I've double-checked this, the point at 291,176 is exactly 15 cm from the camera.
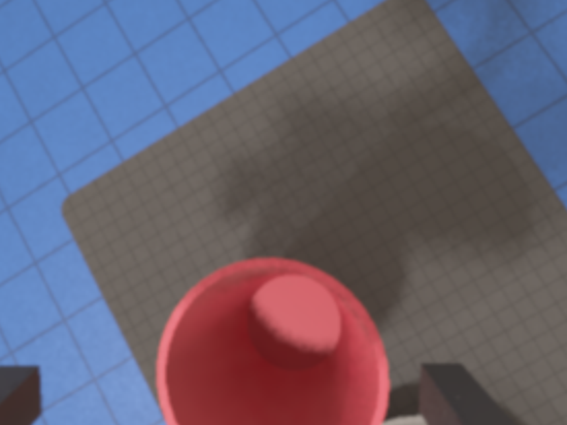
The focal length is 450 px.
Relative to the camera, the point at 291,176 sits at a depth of 15 cm.
